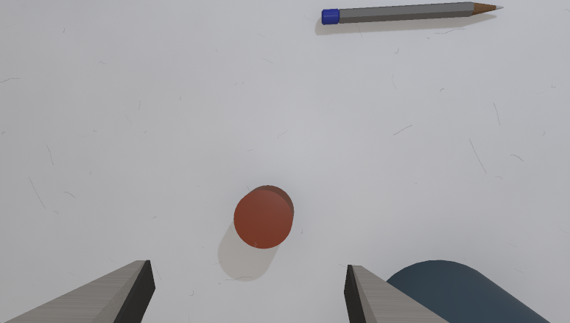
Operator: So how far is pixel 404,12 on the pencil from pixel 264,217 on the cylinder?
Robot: 13.4 centimeters
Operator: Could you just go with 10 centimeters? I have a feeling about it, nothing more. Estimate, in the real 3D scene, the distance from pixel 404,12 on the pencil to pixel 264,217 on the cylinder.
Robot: 13.4 centimeters
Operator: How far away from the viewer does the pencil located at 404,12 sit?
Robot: 18.6 centimeters
